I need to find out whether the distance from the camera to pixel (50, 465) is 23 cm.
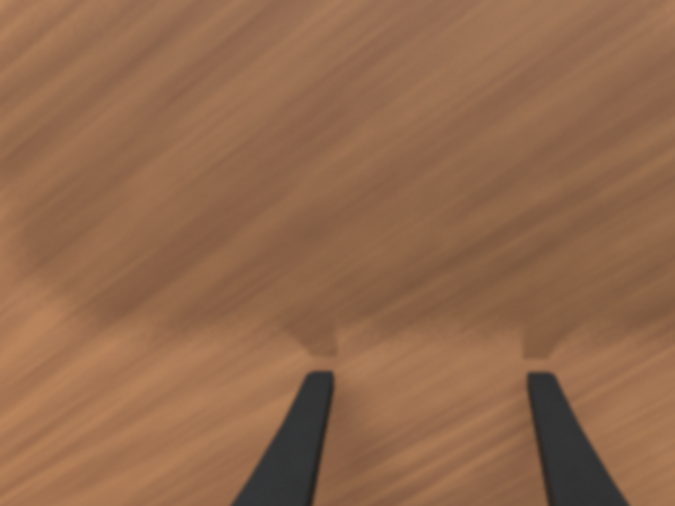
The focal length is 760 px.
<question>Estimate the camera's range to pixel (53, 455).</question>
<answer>17.3 cm</answer>
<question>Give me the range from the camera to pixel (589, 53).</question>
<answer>12.3 cm</answer>
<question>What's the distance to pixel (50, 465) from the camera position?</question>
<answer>17.4 cm</answer>
